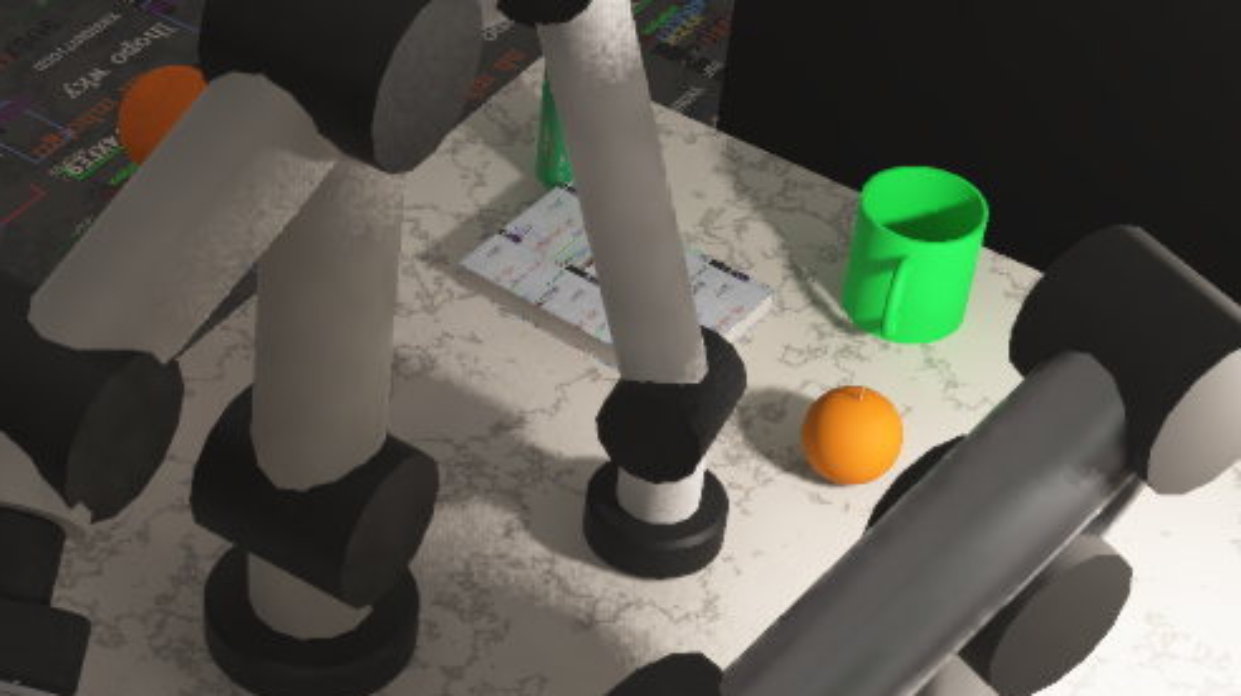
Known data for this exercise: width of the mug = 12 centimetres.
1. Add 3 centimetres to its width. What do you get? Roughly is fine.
15 centimetres.
